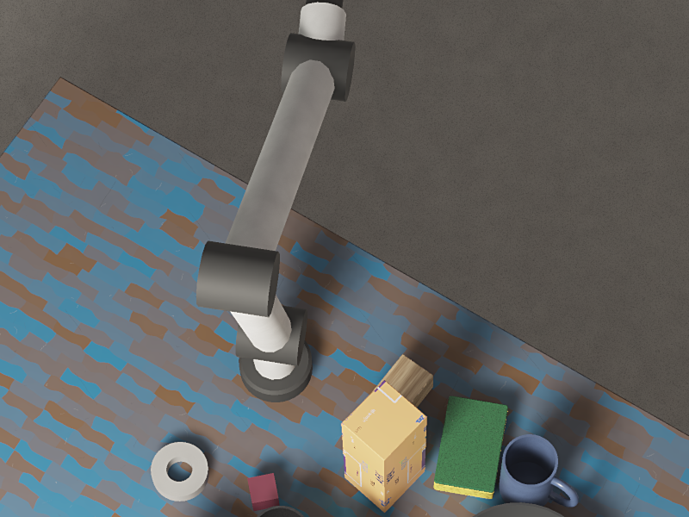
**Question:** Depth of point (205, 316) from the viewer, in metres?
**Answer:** 3 meters

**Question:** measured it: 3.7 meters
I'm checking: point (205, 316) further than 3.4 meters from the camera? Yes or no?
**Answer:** yes

